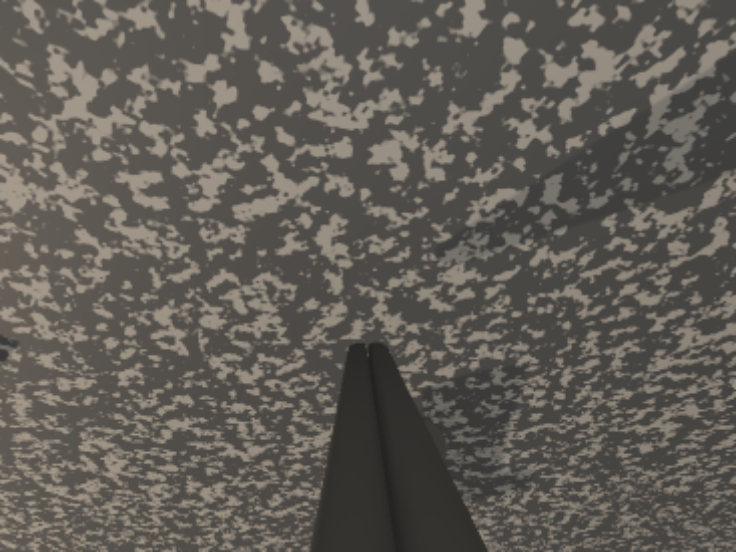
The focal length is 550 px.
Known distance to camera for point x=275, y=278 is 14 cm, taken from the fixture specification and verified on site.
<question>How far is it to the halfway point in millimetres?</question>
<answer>70 mm</answer>
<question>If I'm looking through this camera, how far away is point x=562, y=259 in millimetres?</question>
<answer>146 mm</answer>
